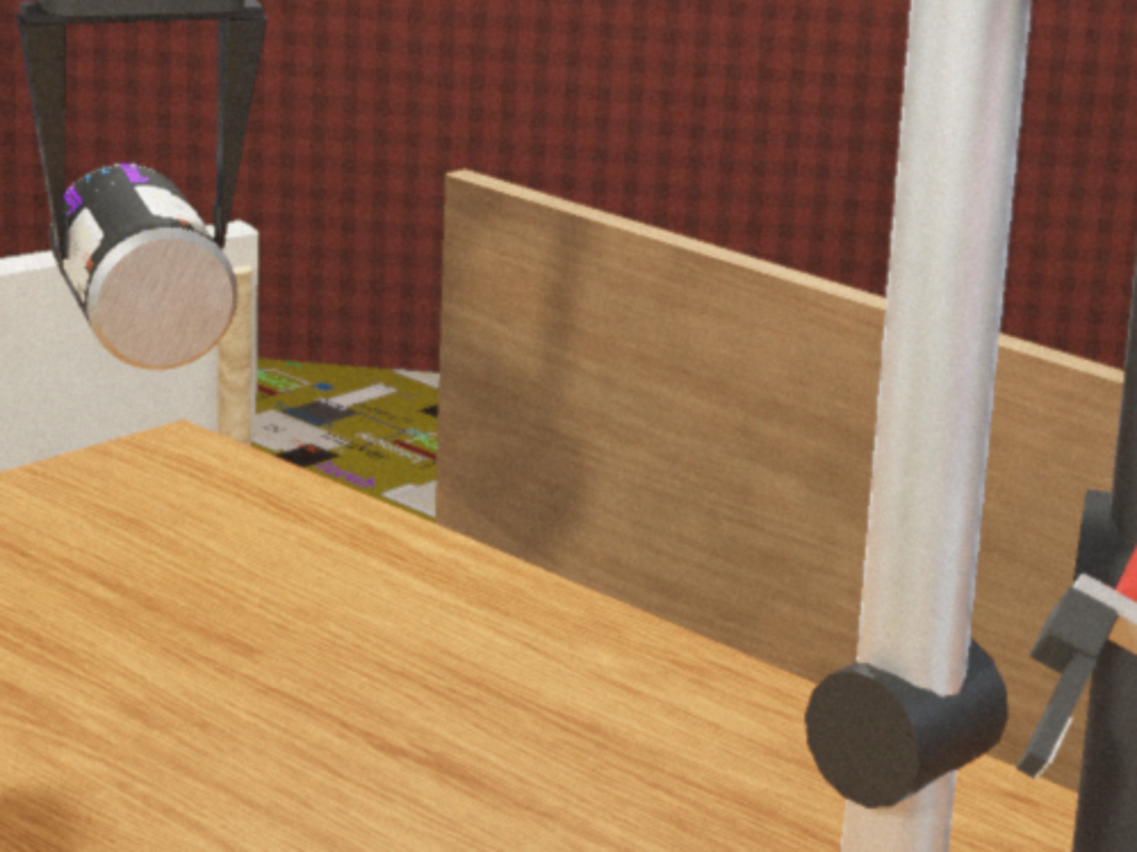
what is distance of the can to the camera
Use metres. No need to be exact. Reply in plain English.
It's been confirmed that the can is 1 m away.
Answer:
The distance from the camera to the can is 1 m.
